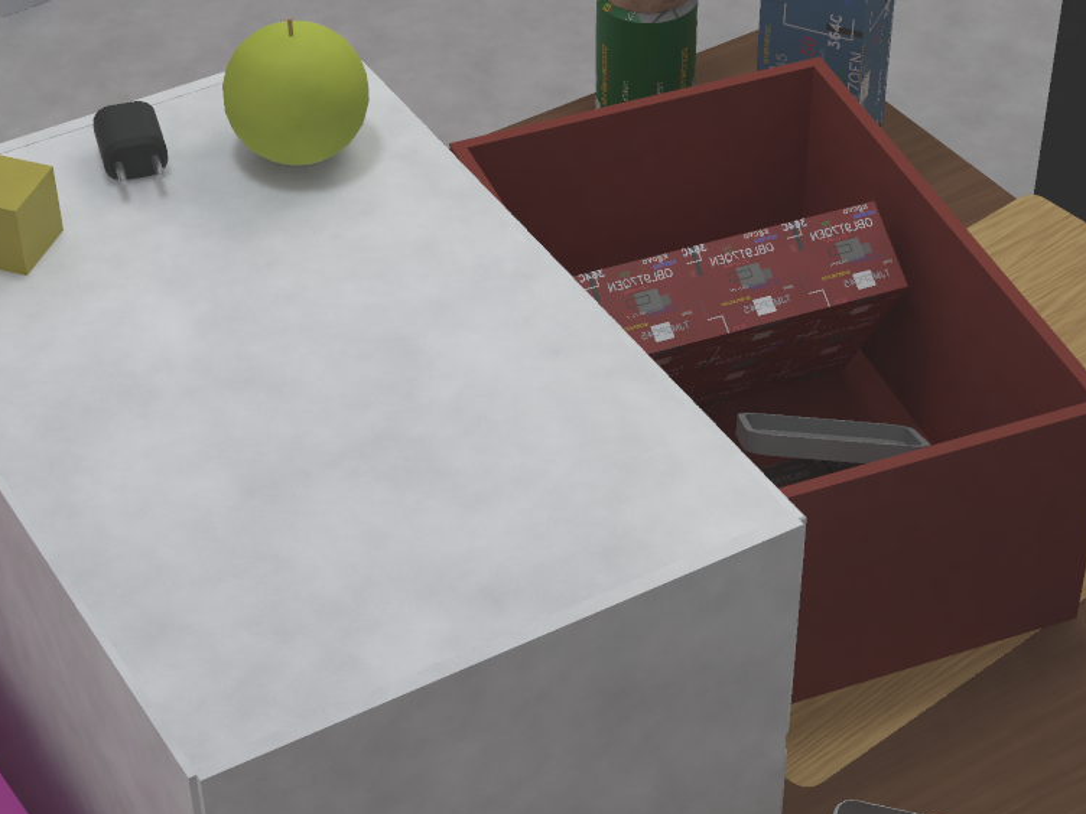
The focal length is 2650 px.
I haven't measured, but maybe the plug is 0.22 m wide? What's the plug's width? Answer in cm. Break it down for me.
Distance from the camera ≈ 137.1 cm
Edge pixels: (100, 149), (162, 136)
Size in pixels = √((162 − 100)² + (149 − 136)²) = 63 px
Actual size = distance from the camera × size in pixels / focal length = 137.1 × 63 / 2650 = 3.3 cm
